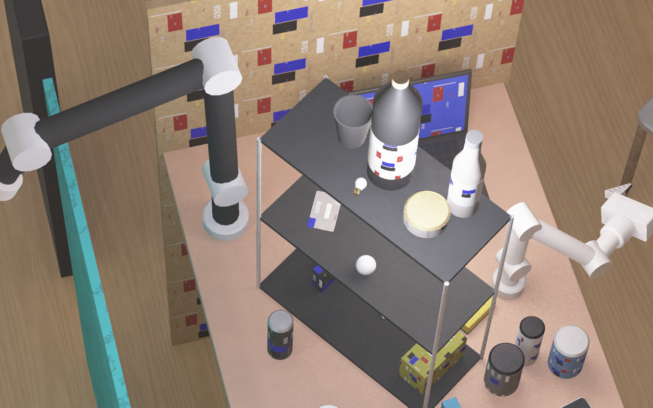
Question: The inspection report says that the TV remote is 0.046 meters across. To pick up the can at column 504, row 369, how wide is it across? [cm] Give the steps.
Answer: Depth ~ 417.1 cm
Opposite edges: (486, 365), (521, 373)
Apparent size = sqrt((521 - 486)**2 + (373 - 365)**2) = 36 px
Focal length ~ 2050 px
True size = depth * apparent size / focal length = 417.1 * 36 / 2050 = 7.3 cm
